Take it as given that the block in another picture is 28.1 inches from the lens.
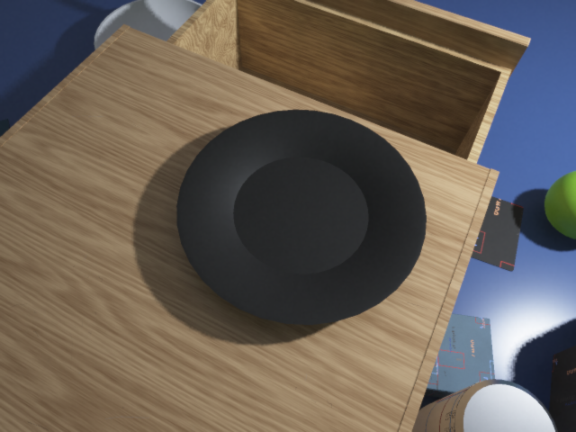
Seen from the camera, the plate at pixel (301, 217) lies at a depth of 11.7 inches.
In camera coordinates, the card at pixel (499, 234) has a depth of 19.3 inches.
